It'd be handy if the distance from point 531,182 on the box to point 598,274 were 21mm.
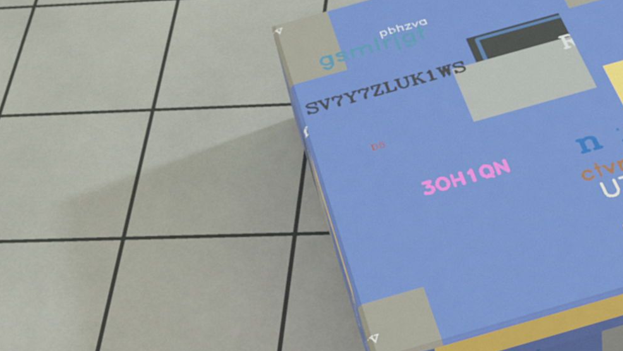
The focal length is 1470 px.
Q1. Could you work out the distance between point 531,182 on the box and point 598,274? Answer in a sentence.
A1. Measured in 3D, the distance from point 531,182 on the box to point 598,274 is 24mm.

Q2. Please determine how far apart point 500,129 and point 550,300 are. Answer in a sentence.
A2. The Euclidean distance from point 500,129 to point 550,300 measures 40mm.

